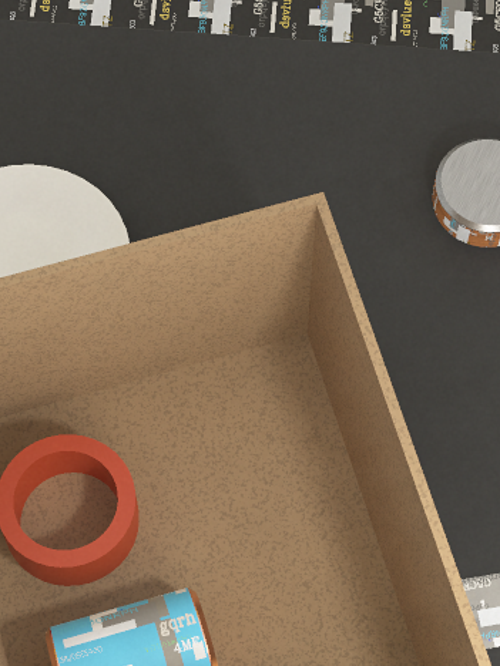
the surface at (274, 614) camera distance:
1.36 m
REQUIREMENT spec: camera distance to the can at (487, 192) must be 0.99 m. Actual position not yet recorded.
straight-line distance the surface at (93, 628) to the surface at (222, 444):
0.2 m
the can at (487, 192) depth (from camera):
1.47 m
